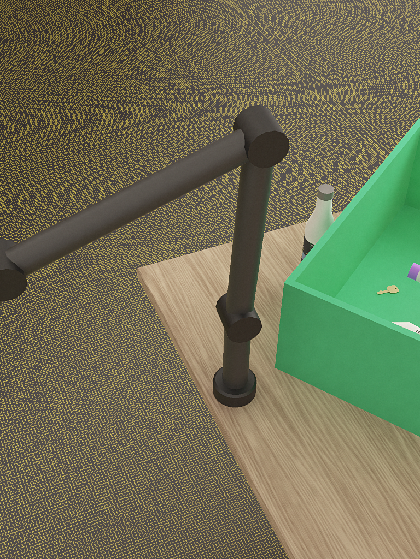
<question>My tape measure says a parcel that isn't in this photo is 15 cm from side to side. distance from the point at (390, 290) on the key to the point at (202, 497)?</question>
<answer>94 cm</answer>
